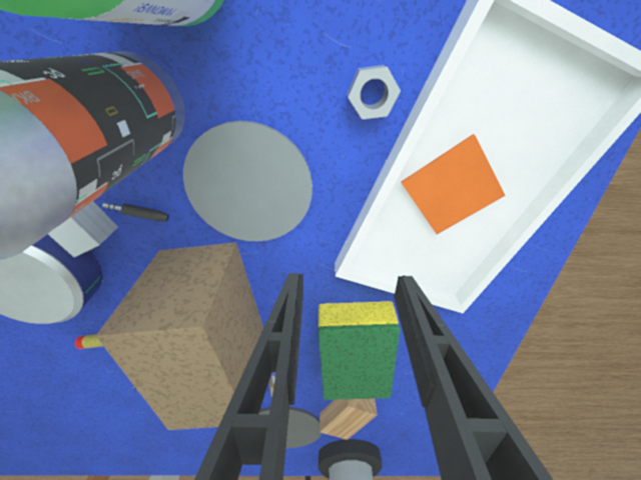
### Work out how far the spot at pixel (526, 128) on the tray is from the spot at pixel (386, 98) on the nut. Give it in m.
0.095 metres

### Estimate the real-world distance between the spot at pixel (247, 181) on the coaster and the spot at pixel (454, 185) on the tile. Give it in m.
0.143 metres

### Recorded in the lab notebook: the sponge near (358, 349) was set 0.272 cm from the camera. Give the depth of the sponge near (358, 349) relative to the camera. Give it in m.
About 0.272 metres, going by the photo. Is 0.272 cm a typo?

